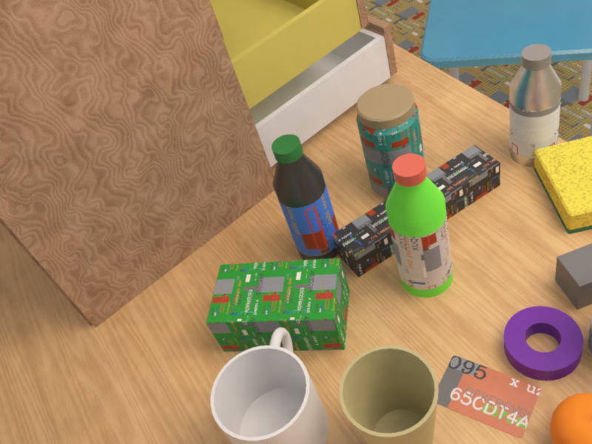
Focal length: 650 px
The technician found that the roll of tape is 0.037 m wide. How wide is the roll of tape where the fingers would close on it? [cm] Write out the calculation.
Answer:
Real span ≈ 3.7 cm (as stated)
Answer: 3.7 cm
